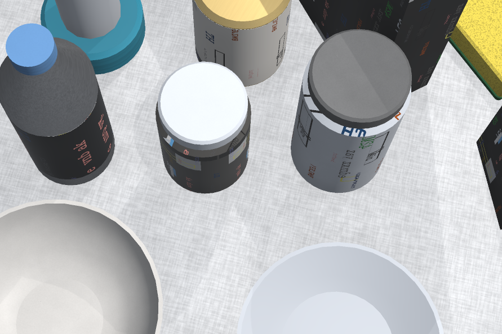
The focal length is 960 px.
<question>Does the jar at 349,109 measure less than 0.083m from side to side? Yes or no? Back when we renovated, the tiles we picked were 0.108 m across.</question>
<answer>Yes.</answer>
